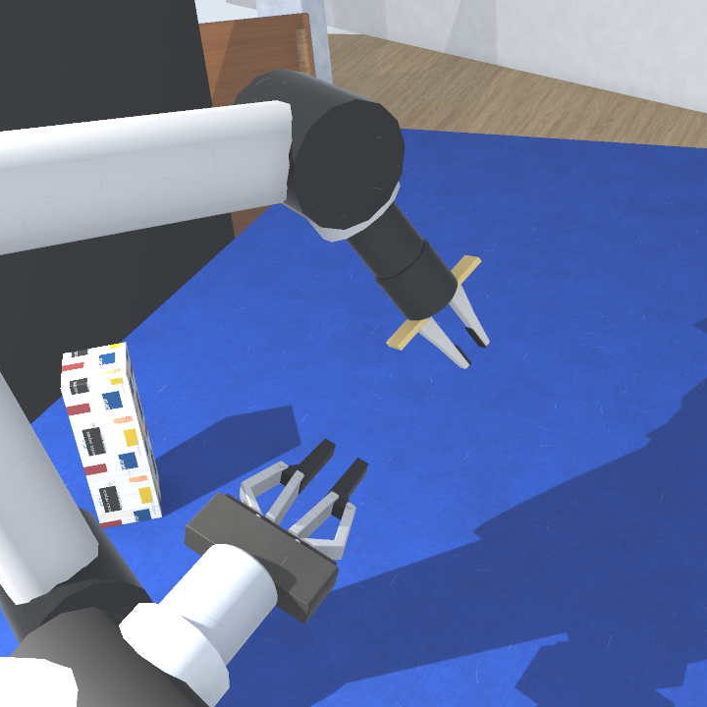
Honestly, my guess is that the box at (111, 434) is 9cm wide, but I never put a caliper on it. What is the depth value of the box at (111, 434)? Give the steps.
Actual size ≈ 7.3 cm
Endpoints: (77, 444), (146, 427)
Apparent size = √((146 - 77)² + (444 - 427)²) = 71 px
Focal length ≈ 1080 px
Distance from the camera = focal length · actual size / apparent size = 1080 · 7.3 / 71 = 111.0 cm
